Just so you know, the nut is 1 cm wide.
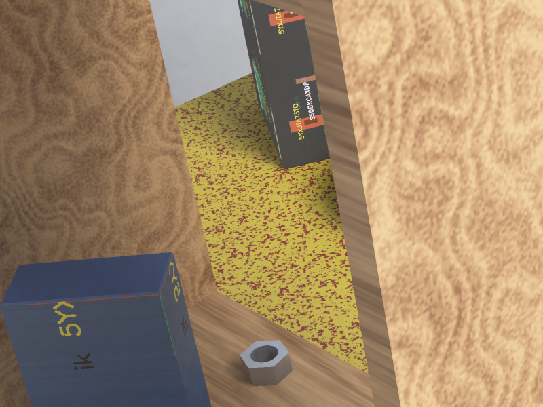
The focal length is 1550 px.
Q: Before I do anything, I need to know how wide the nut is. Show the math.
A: True size ≈ 1.0 cm, as given
Answer: 1.0 cm
